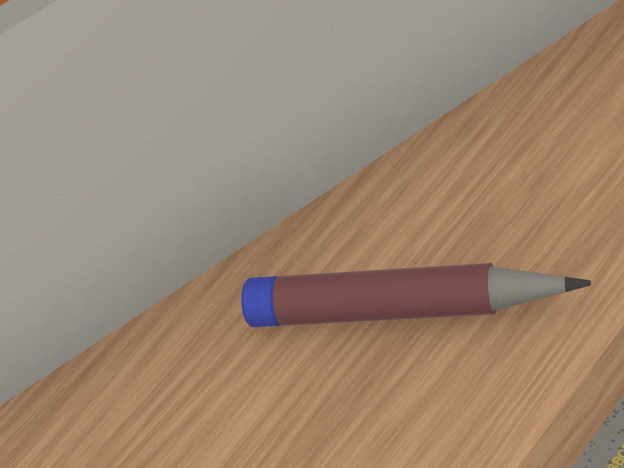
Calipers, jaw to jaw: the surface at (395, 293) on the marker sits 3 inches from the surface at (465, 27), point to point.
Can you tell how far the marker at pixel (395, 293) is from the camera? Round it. 15 inches
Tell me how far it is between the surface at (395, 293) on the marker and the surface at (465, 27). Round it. 3 inches
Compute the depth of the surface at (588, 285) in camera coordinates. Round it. 15 inches
